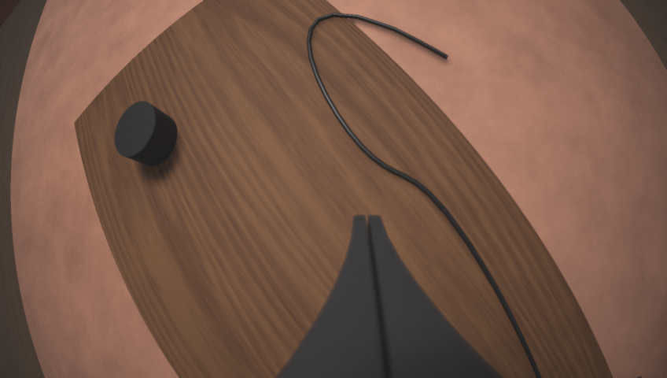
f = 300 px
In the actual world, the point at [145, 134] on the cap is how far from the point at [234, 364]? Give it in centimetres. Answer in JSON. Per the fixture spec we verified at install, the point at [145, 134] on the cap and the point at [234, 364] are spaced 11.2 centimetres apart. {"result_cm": 11.2}
